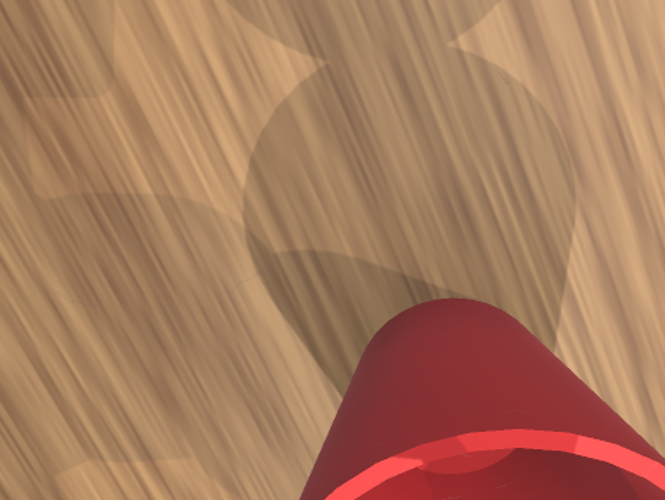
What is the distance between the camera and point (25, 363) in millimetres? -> ~213 millimeters.
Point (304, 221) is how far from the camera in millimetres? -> ~196 millimeters.
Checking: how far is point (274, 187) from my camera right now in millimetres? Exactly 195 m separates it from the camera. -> That 195 m doesn't fit this picture. I'd estimate 195 millimeters.
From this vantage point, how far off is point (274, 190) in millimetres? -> ~195 millimeters.
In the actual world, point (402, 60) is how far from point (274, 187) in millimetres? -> ~48 millimeters.
